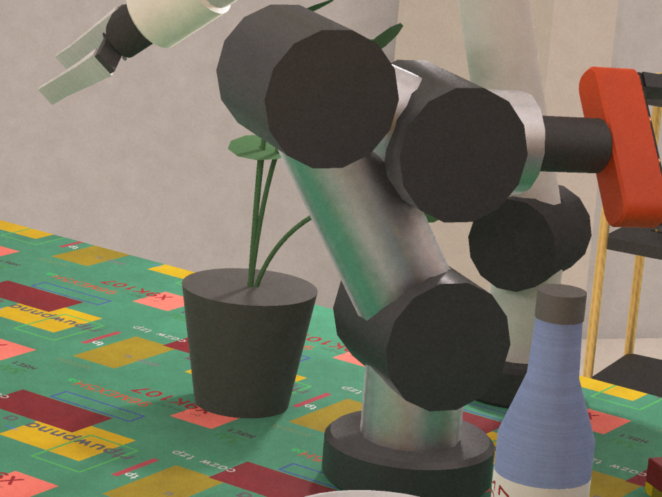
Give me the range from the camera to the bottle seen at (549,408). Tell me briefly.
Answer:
Around 1.32 m.
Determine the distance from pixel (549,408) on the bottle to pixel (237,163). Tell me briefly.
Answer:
Straight line: 3.35 m.
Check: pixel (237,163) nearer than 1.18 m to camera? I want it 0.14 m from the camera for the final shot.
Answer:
no
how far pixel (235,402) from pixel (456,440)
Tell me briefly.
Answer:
Straight line: 0.21 m.
